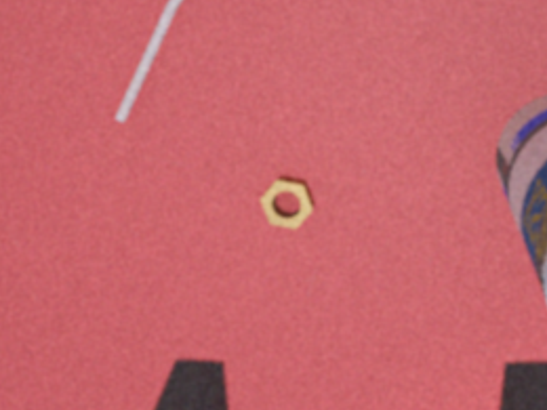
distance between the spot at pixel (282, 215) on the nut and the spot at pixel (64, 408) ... 15.5 cm
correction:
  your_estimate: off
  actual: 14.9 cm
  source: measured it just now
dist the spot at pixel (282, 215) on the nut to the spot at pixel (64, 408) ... 14.9 cm
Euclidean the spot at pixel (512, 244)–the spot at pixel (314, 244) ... 8.3 cm
